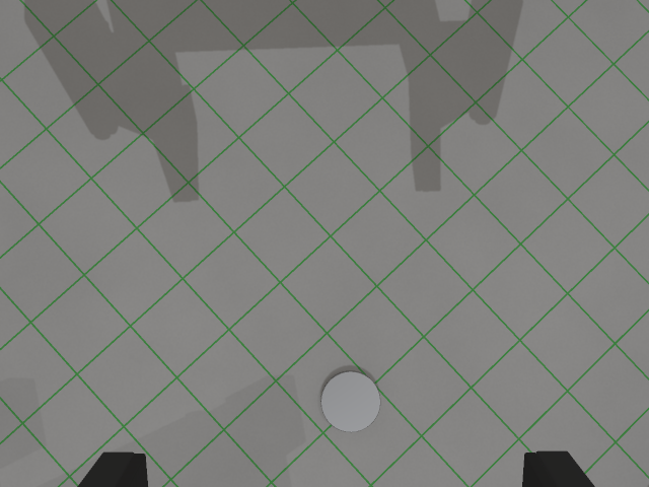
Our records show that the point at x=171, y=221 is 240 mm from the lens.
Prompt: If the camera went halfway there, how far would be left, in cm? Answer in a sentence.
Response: Going by the figure you gave, it's 12 cm.

